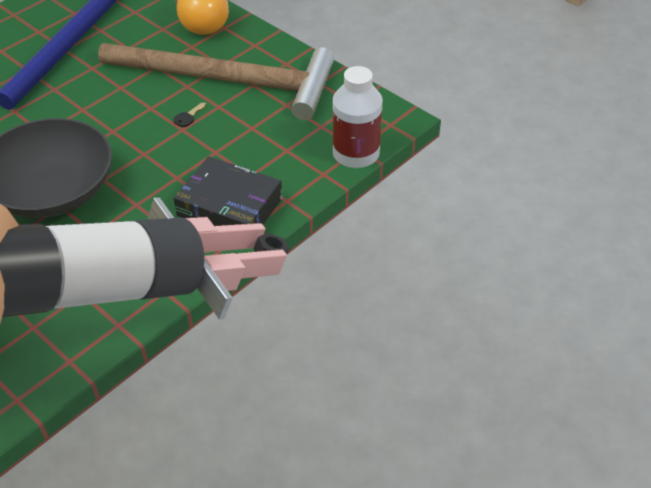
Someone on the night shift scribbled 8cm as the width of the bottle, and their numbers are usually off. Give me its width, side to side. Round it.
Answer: 5cm
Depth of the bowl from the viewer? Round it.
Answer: 103cm
